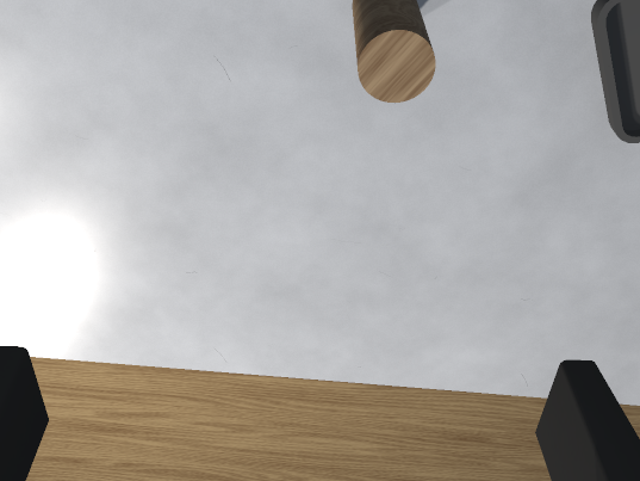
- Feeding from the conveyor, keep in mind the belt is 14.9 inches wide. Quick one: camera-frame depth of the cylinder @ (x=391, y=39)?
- 10.8 inches
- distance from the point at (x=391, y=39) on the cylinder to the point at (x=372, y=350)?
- 10.8 inches
